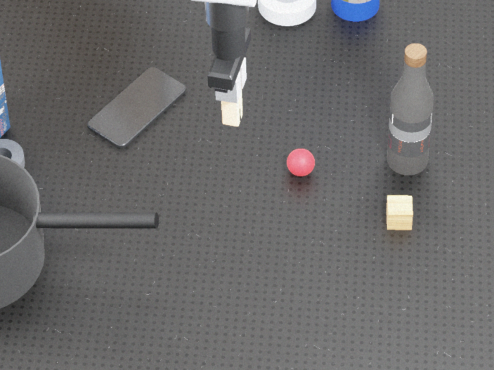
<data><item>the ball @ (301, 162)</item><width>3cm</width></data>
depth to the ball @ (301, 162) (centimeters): 214
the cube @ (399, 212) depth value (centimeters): 209
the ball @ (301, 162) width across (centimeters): 3
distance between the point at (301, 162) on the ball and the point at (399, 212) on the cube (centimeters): 13
